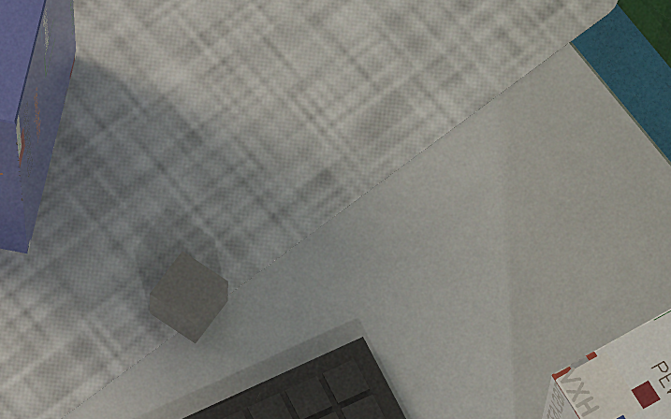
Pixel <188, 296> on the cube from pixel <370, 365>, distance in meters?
0.09 m.
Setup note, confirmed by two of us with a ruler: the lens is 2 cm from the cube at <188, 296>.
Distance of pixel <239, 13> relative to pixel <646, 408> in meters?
0.37 m.
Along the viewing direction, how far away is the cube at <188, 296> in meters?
I think there's been a mix-up: it looks like 2.01 m, not 2 cm.
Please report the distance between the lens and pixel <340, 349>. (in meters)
2.02 m.
